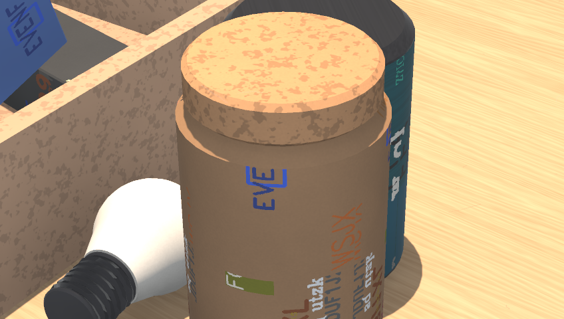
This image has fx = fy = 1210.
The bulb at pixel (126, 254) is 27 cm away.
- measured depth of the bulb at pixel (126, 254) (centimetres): 27
